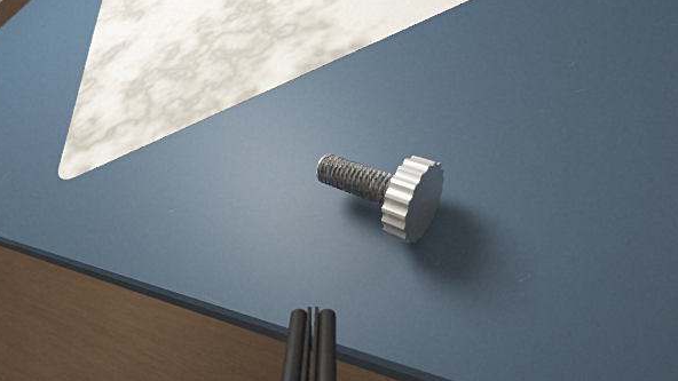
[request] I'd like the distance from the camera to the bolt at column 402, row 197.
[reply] The camera is separated from the bolt at column 402, row 197 by 4.8 inches.
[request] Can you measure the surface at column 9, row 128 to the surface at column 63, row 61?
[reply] The Euclidean distance from the surface at column 9, row 128 to the surface at column 63, row 61 measures 2.9 inches.
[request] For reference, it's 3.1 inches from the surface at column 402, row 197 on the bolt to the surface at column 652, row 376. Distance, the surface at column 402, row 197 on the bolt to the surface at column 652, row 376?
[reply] Taking depth into account, the surface at column 402, row 197 on the bolt and the surface at column 652, row 376 are 3.1 inches apart.
